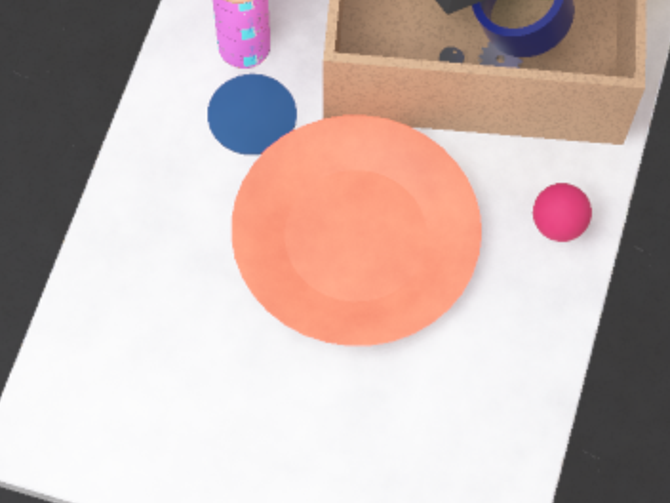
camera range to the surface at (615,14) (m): 1.68
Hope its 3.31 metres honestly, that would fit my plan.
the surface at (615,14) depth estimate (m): 1.68
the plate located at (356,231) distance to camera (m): 1.58
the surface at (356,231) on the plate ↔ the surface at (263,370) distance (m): 0.16
